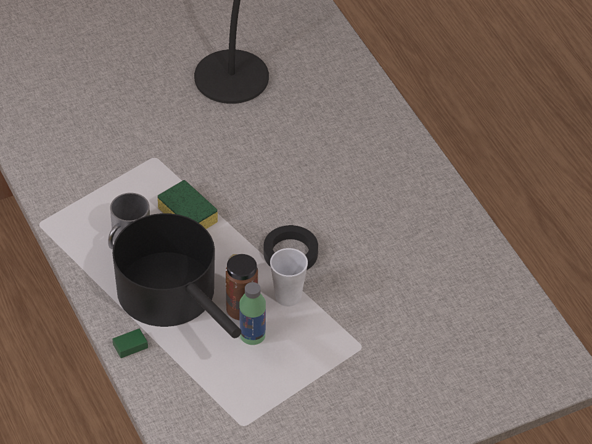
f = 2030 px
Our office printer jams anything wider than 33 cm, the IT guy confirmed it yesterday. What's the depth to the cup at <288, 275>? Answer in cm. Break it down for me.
Actual size: about 6.2 cm
Opposite edges: (272, 277), (304, 277)
Apparent size = 304 - 272 = 32 px
Distance = focal length * actual size / apparent size = 2030 * 6.2 / 32 = 393.3 cm
